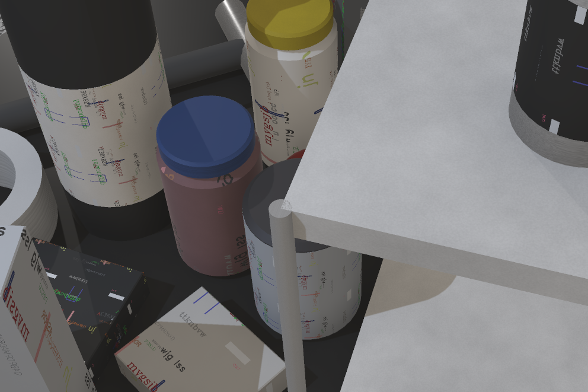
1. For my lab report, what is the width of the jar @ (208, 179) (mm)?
approx. 59mm
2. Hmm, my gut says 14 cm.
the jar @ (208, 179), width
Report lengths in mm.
approx. 59mm
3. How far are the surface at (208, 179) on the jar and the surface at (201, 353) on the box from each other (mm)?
approx. 111mm
